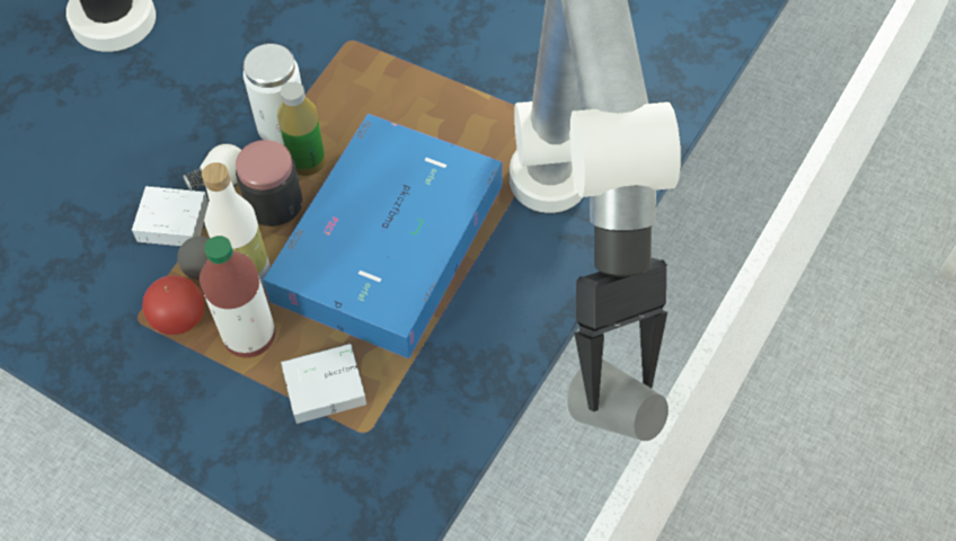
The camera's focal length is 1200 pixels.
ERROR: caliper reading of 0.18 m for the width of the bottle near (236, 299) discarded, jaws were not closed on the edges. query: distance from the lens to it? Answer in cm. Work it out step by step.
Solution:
Real size ≈ 6.3 cm
Edge pixels: (209, 304), (262, 287)
Apparent size = √((262 - 209)² + (304 - 287)²) = 56 px
Distance from the camera = focal length × real size / apparent size = 1200 × 6.3 / 56 = 135.0 cm
